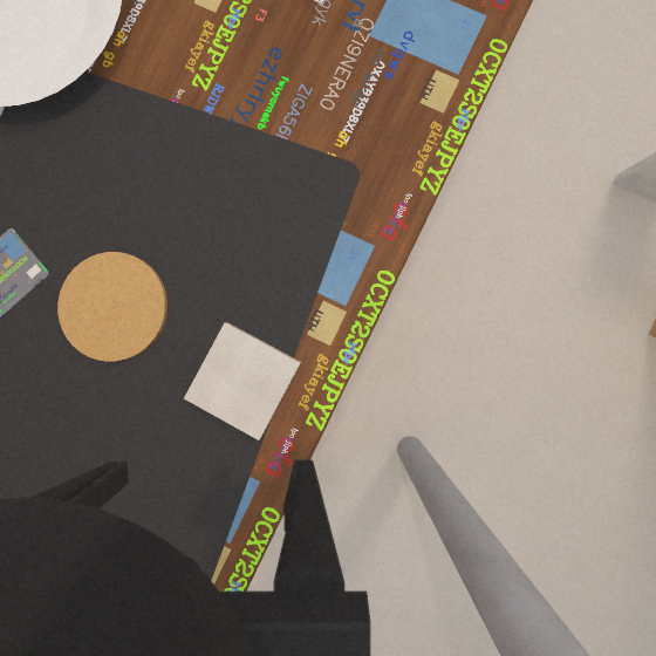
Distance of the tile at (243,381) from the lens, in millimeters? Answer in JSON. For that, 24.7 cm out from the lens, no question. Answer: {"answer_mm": 247}
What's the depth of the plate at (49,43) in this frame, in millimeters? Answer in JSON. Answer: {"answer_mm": 269}
